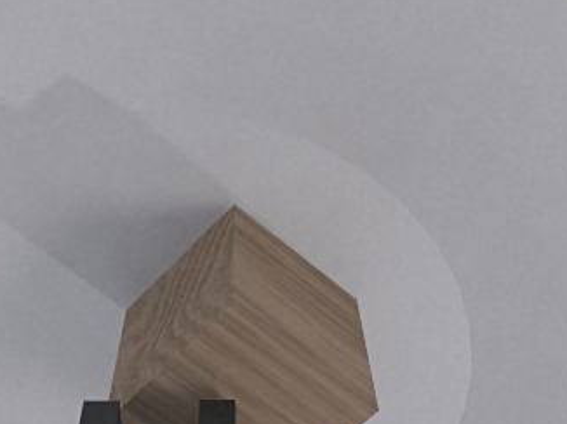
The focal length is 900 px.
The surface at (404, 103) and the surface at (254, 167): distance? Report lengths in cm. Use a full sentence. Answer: A straight line from the surface at (404, 103) to the surface at (254, 167) would be 2.9 cm long.
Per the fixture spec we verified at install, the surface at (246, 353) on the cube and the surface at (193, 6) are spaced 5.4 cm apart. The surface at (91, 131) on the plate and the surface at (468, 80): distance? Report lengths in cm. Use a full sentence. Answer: The segment joining the surface at (91, 131) on the plate and the surface at (468, 80) has a length of 6.4 cm.
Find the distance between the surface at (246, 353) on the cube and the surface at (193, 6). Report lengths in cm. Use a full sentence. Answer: Going straight from the surface at (246, 353) on the cube to the surface at (193, 6) covers 5.4 cm.
